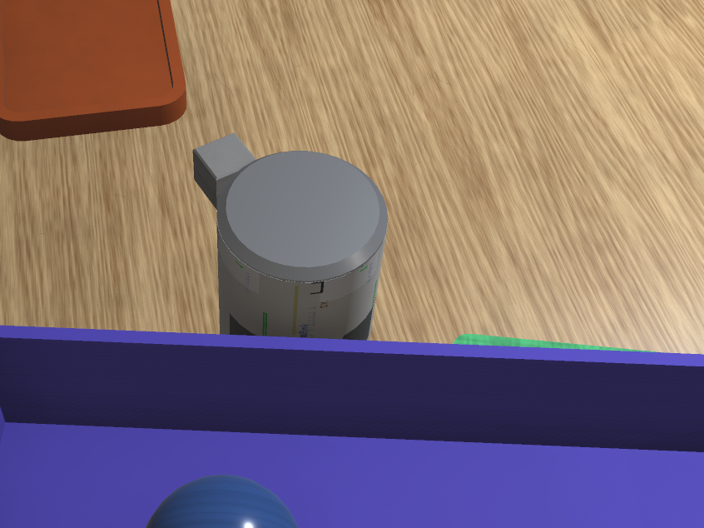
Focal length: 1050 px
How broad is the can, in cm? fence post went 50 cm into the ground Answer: approx. 7 cm
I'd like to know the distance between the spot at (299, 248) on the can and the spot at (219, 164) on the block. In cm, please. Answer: approx. 15.5 cm
